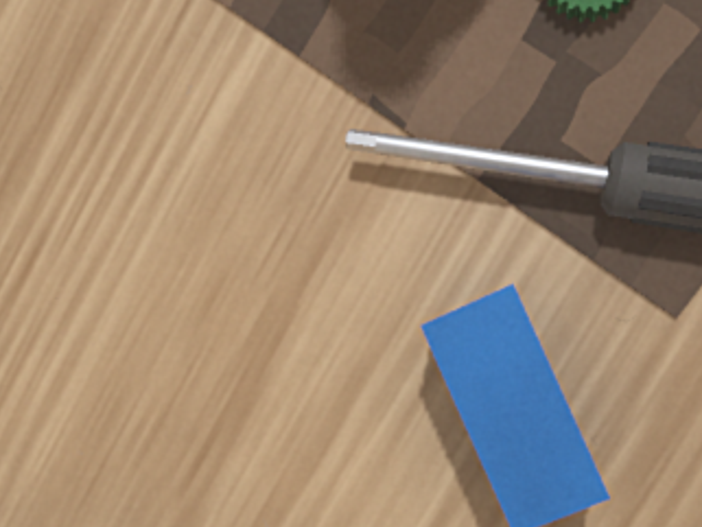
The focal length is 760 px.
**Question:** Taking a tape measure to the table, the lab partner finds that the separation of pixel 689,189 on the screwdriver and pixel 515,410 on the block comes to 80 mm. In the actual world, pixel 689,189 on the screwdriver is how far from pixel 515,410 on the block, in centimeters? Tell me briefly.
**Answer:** You said it's 8 centimeters.

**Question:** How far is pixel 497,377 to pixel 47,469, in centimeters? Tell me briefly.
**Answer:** 17.4 centimeters

